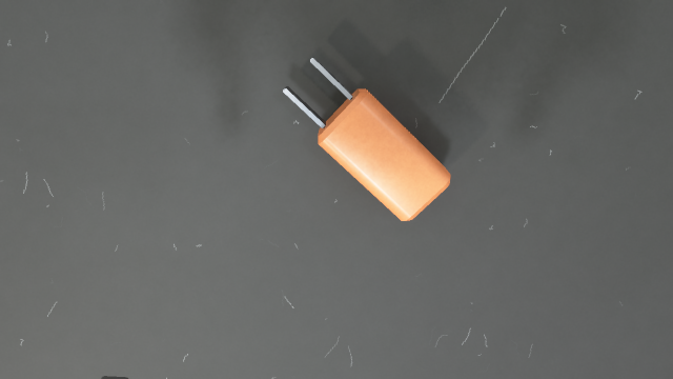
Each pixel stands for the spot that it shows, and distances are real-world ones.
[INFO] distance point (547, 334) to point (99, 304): 18 cm
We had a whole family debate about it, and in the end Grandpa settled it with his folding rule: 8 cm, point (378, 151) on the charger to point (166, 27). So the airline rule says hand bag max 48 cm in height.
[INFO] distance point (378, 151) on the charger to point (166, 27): 8 cm
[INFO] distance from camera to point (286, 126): 16 cm
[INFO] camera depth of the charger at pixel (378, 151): 15 cm
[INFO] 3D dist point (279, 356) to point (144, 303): 6 cm
